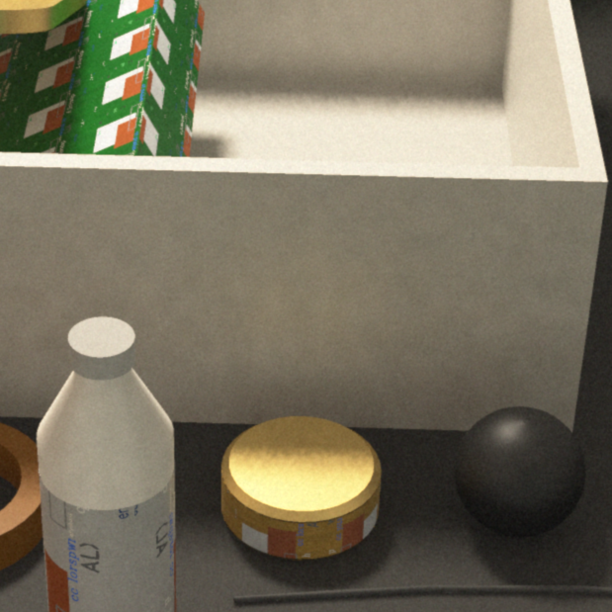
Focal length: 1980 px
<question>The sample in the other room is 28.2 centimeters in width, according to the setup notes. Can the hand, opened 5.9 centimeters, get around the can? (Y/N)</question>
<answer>N</answer>
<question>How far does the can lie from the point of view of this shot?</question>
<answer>about 103.8 centimeters</answer>
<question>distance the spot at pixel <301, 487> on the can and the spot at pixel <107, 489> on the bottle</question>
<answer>about 16.5 centimeters</answer>
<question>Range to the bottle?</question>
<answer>about 90.2 centimeters</answer>
